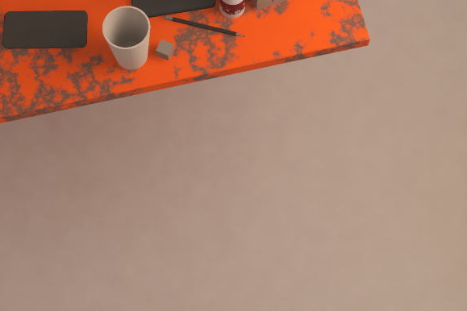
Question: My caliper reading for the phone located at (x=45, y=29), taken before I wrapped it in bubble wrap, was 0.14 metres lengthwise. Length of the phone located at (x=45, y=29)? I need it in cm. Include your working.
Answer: True size = 14.0 cm (given)
There's nothing to calculate: the length is 14.0 cm.
